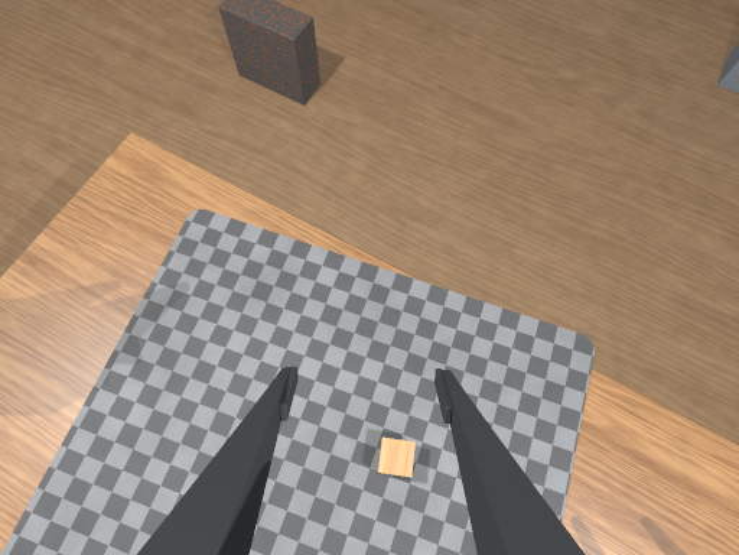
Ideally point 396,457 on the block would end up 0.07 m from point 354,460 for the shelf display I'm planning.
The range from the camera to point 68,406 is 0.47 m.
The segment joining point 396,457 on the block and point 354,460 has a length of 0.05 m.
